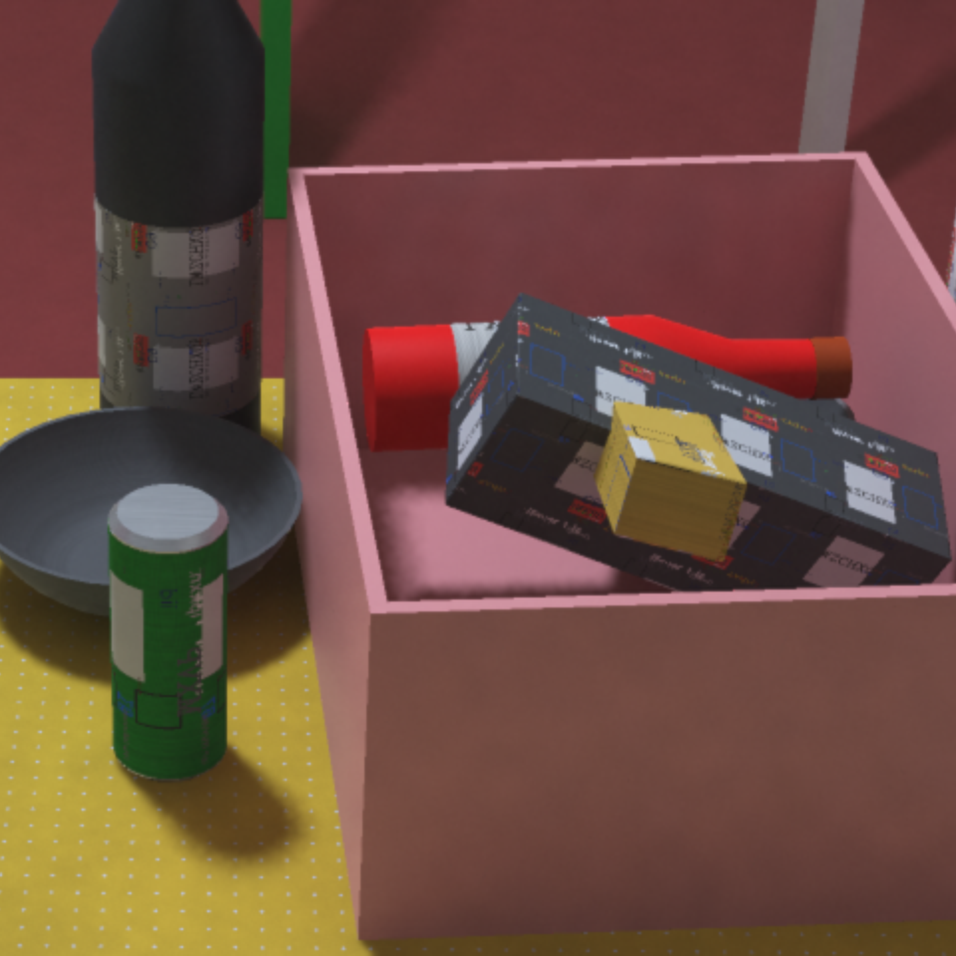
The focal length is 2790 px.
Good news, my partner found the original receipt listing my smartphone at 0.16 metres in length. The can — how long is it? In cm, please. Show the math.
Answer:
Distance ≈ 125.8 cm
Edge pixels: (167, 484), (167, 781)
Apparent span = 781 − 484 = 297 px
Physical span = distance × apparent span ÷ focal length = 125.8 × 297 ÷ 2790 = 13.4 cm
